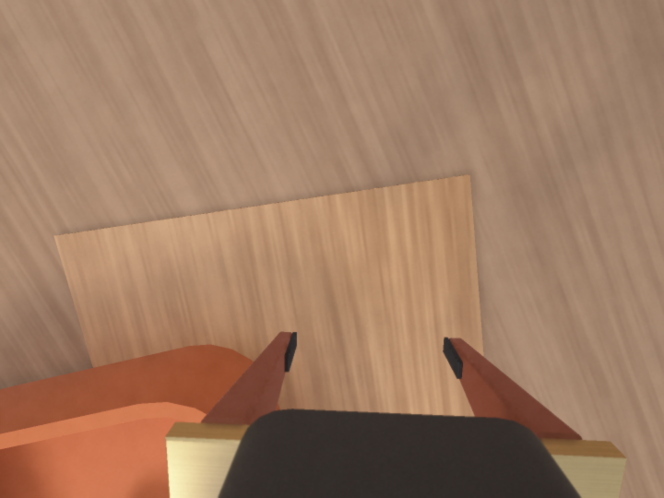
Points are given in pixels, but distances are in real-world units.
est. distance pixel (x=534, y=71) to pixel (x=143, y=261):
203 millimeters
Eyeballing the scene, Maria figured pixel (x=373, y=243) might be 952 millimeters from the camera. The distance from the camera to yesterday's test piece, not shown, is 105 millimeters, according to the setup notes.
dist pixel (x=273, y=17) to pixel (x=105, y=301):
159 millimeters
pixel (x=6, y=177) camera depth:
191 millimeters
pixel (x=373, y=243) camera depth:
189 millimeters
